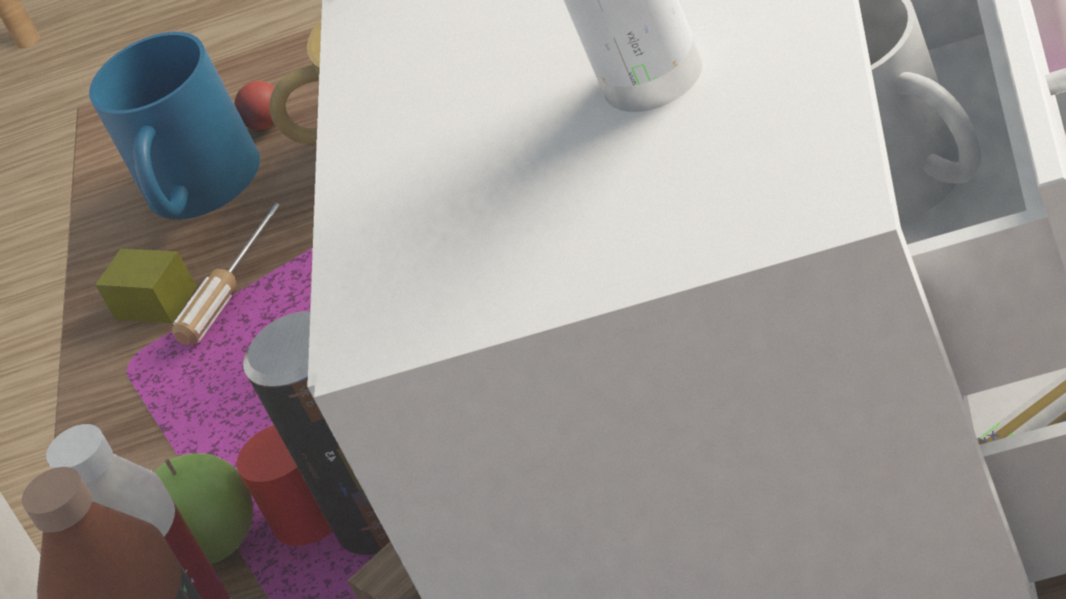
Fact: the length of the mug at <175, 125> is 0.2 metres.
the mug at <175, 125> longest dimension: 0.2 metres
